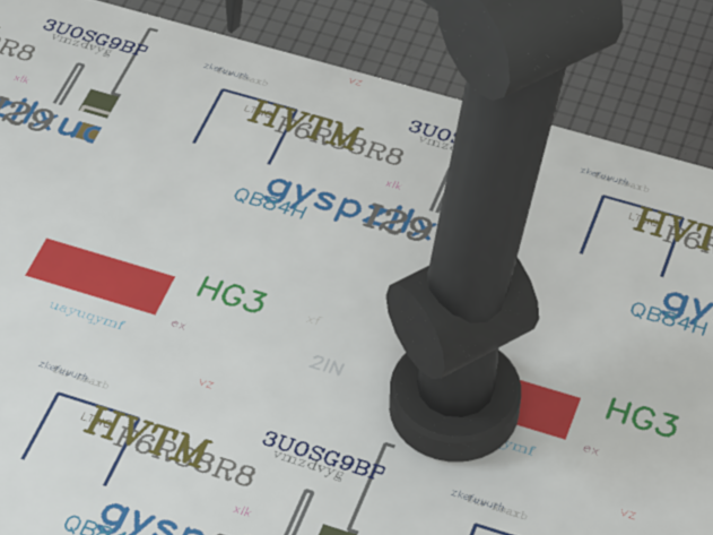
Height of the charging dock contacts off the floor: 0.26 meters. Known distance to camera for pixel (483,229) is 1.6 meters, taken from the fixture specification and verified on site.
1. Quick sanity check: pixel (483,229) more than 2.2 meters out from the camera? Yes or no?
no
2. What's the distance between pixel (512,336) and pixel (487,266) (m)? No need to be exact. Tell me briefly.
0.1 meters
